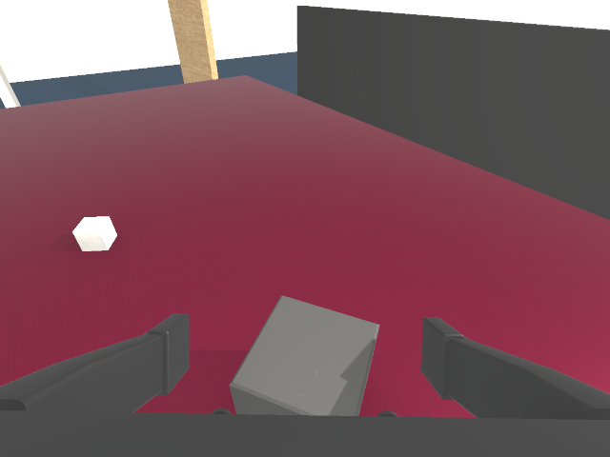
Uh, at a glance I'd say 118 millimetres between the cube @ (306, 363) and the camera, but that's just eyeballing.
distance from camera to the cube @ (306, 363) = 143 millimetres
